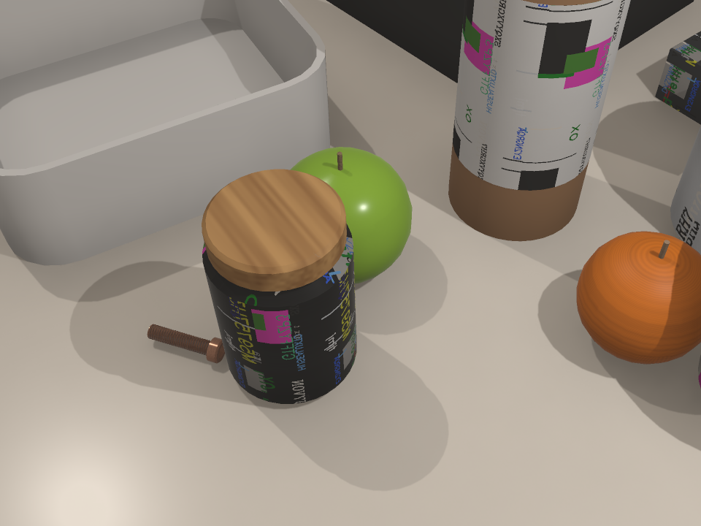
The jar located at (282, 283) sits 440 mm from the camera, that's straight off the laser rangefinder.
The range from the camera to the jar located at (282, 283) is 440 mm.
